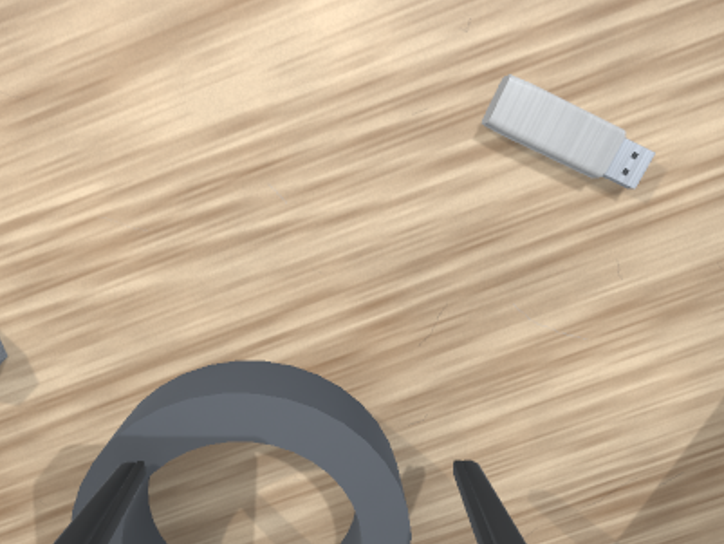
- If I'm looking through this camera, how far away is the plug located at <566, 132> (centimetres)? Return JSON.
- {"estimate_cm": 15}
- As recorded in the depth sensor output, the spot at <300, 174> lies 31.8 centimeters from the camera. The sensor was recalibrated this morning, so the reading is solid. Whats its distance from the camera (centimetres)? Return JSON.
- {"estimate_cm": 31.8}
